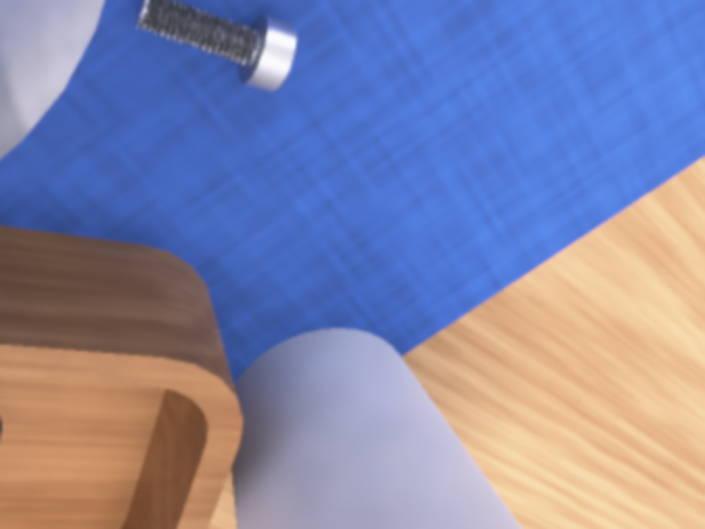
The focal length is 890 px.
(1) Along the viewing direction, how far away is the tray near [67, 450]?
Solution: 9.7 inches.
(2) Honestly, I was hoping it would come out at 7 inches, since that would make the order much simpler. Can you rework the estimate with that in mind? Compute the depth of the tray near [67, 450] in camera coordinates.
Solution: 9.7 inches.
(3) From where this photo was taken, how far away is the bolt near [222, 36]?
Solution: 7.3 inches.
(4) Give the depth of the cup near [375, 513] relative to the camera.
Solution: 7.5 inches.
